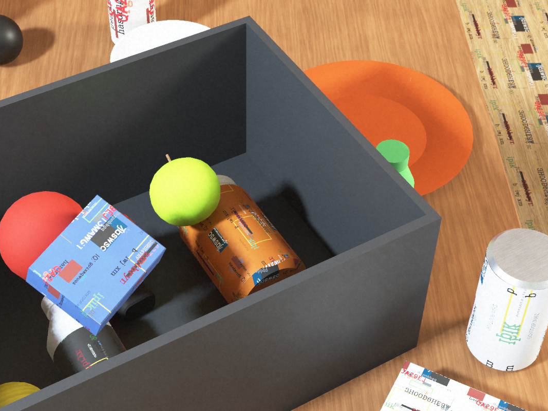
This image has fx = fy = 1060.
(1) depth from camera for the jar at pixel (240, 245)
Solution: Depth: 927mm.
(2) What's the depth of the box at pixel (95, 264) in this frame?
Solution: Roughly 810mm from the viewpoint.
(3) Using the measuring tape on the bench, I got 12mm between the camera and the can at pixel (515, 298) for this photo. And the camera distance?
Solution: I think there's been a mix-up: it looks like 856mm, not 12mm.
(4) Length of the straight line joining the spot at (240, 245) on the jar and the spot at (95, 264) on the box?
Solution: Just about 159mm.
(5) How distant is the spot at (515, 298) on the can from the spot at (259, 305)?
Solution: Around 224mm, point to point.
